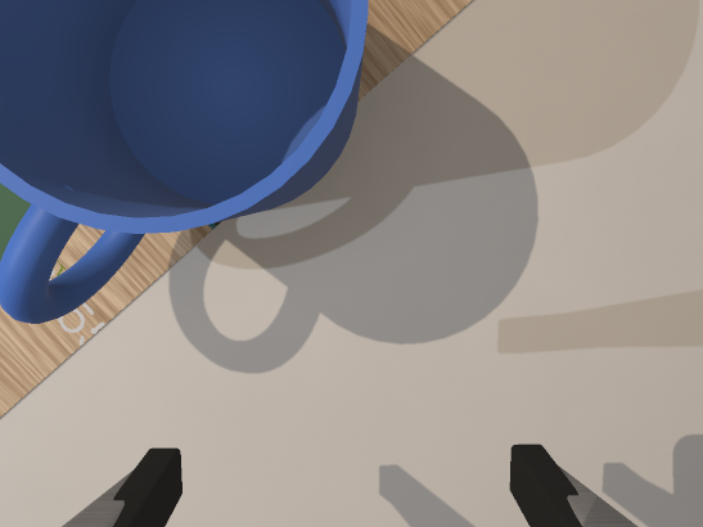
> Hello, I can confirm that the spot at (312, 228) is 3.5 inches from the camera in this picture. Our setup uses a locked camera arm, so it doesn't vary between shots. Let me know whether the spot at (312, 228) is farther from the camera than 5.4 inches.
no
